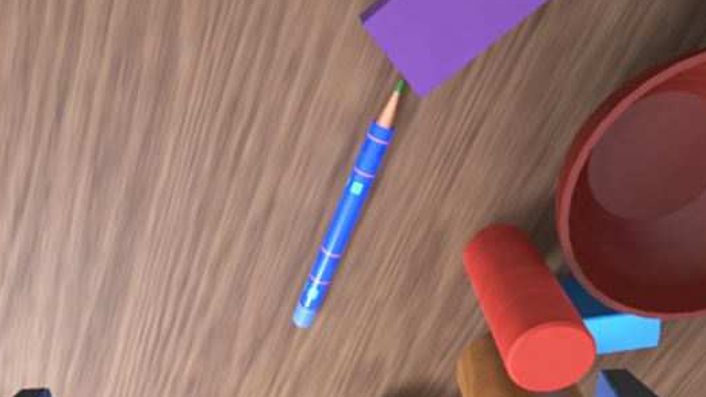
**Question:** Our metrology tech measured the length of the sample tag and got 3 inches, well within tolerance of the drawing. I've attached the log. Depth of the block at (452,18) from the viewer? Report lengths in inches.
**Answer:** 7.6 inches

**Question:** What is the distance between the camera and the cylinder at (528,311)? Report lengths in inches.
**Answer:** 7.8 inches

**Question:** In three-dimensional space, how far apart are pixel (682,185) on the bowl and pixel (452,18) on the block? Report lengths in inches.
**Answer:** 5.1 inches

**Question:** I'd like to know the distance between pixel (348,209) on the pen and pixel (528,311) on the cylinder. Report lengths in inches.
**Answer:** 3.2 inches

